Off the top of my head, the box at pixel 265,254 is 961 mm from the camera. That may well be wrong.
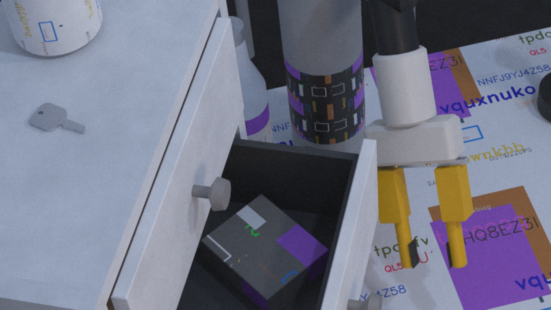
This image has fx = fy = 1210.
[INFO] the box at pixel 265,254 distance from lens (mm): 1119
